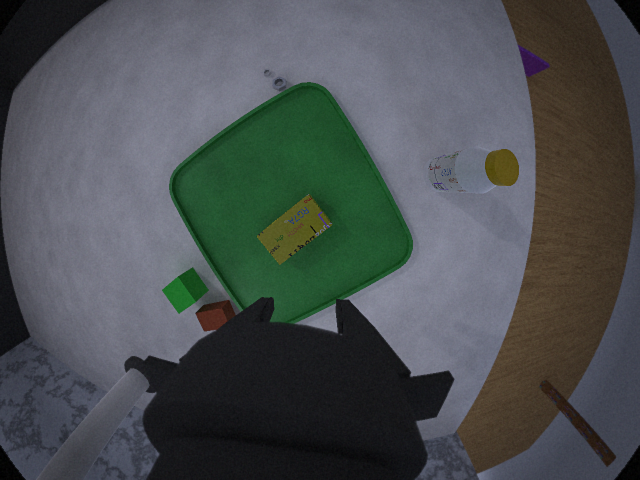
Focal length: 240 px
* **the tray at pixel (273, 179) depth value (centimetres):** 26.7
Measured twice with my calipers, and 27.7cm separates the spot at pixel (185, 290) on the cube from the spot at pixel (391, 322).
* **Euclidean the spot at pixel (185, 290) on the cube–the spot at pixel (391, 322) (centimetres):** 27.7
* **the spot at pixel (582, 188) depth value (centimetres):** 111.1
